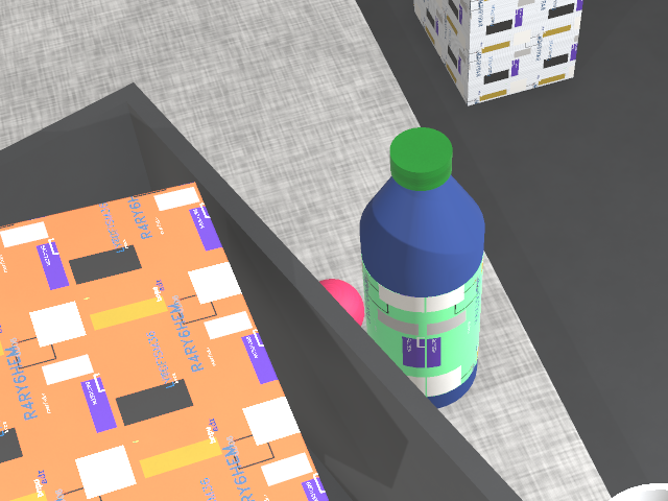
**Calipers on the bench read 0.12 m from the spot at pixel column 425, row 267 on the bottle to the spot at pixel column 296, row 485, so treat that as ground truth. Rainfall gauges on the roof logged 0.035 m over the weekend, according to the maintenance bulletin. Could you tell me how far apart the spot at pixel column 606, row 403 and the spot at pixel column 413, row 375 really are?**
I get 0.796 m.

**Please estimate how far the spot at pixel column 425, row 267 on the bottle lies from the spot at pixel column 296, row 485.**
I get 0.12 m.

